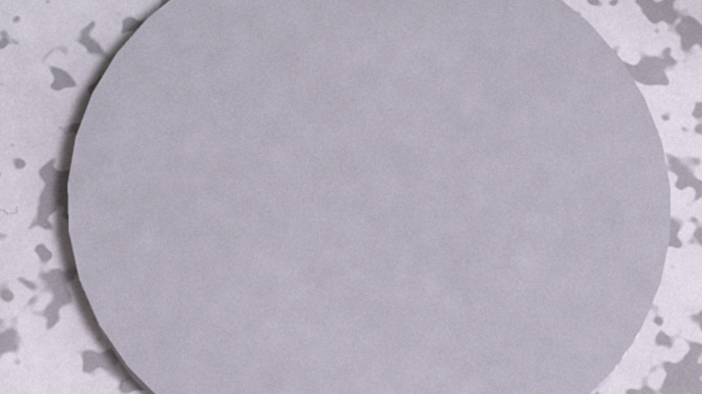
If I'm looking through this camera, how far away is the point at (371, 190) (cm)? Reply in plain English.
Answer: The distance from the camera to the point at (371, 190) is 27.6 cm.
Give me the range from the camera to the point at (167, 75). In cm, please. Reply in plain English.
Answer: The range from the camera to the point at (167, 75) is 28.4 cm.
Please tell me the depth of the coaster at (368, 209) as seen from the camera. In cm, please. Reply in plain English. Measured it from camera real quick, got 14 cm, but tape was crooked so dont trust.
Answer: The z-distance from the camera to the coaster at (368, 209) is 27.4 cm.
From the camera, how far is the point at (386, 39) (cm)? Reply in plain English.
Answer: Relative to the camera, the point at (386, 39) sits at a depth of 28.8 cm.
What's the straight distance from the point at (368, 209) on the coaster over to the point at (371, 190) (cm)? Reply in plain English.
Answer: The point at (368, 209) on the coaster and the point at (371, 190) are 0.3 cm apart.
